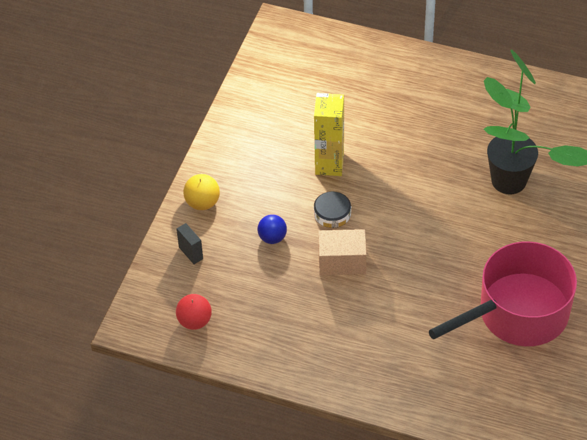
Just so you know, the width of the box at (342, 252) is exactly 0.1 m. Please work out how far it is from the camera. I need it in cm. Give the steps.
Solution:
True size = 10.0 cm (your figure)
Opposite edges: (318, 252), (365, 251)
Size in pixels = sqrt((365 - 318)^2 + (252 - 251)^2) = 47 px
Focal length: about 1670 px
Depth = focal length * true size / size in pixels = 1670 * 10.0 / 47 = 355.3 cm
